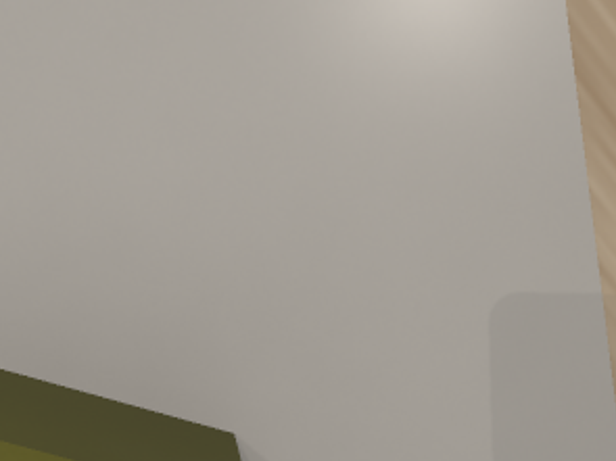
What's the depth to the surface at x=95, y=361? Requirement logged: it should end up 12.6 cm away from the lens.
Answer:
17.4 cm
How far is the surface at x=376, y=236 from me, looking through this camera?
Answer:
17.8 cm
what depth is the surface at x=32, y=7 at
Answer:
16.1 cm
